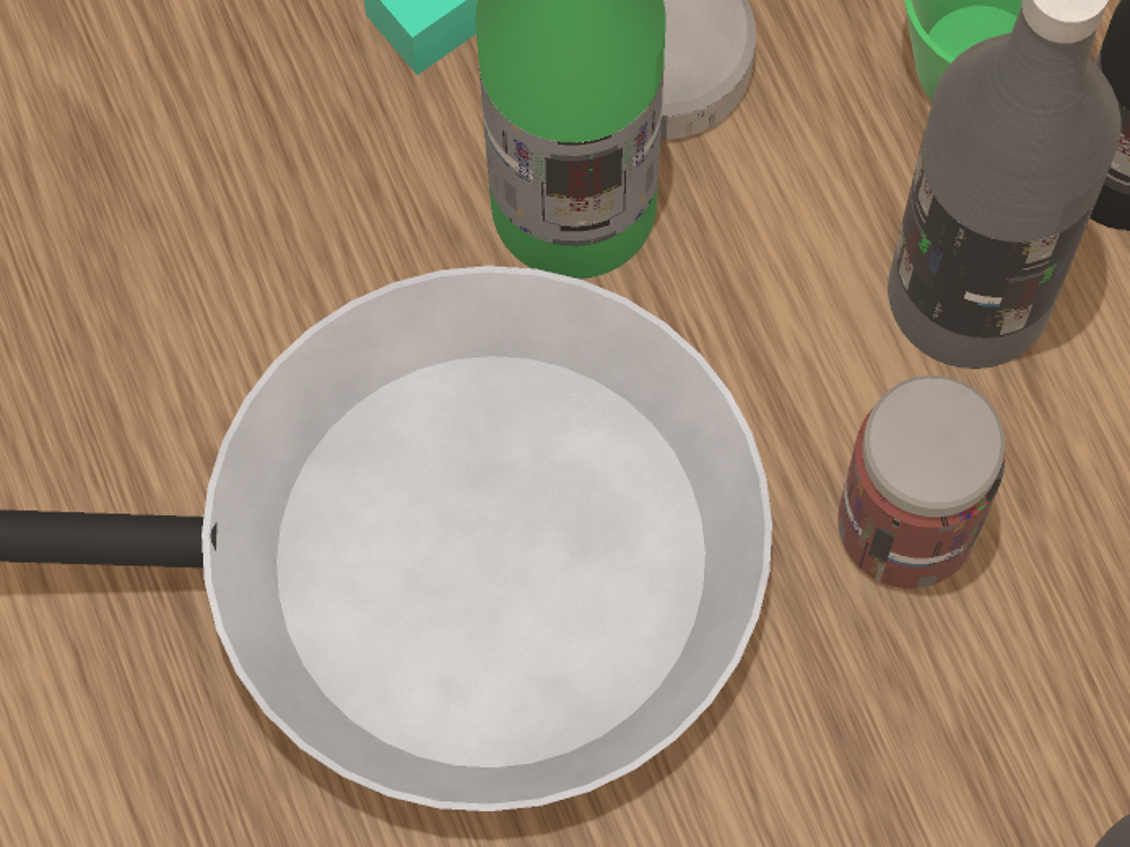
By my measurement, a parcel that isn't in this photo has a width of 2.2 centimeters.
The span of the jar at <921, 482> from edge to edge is 6 centimeters.
